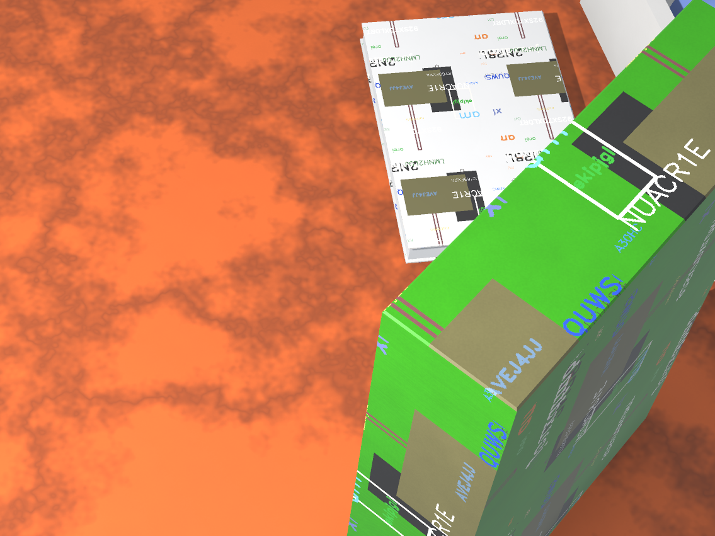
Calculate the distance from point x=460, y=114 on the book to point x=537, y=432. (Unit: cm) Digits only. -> 39
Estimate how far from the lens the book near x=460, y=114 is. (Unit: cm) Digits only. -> 89.7
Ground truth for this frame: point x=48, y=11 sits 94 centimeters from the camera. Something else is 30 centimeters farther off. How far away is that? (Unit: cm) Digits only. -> 124
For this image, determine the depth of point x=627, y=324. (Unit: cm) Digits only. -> 55.9
